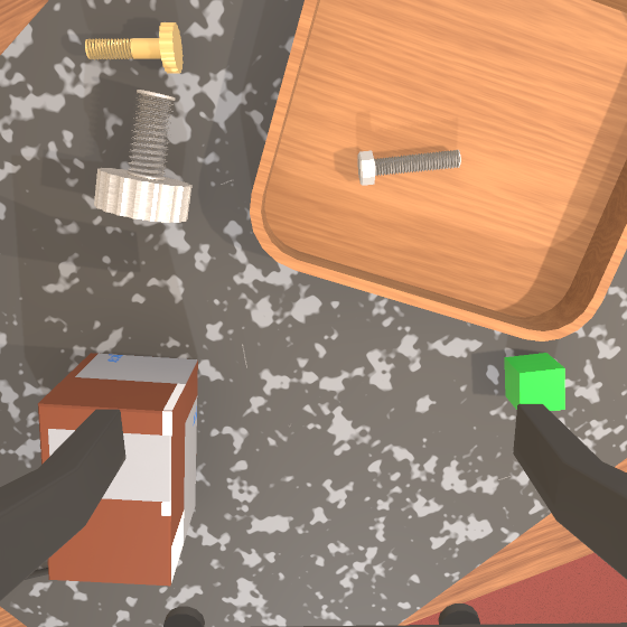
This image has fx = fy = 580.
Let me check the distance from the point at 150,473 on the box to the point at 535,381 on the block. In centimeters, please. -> My estimate is 17.6 cm.
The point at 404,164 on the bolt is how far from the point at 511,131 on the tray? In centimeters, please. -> Straight line: 5.1 cm.
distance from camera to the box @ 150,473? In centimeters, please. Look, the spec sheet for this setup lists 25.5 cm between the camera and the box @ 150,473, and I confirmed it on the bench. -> The depth is 25.5 cm.
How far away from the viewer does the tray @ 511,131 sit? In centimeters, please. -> That's 27.6 cm.
